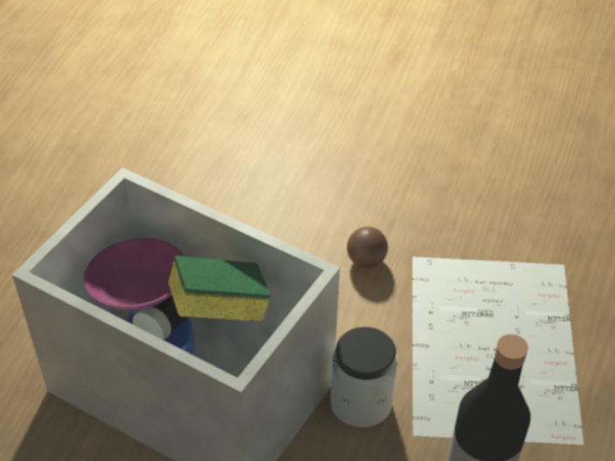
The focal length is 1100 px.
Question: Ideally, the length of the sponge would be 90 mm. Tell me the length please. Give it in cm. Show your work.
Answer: Distance from the camera ≈ 122.3 cm
Opposite edges: (169, 285), (269, 293)
Span in the image = sqrt((269 - 169)^2 + (293 - 285)^2) = 100 px
Actual span = distance from the camera * span in the image / focal length = 122.3 * 100 / 1100 = 11.1 cm
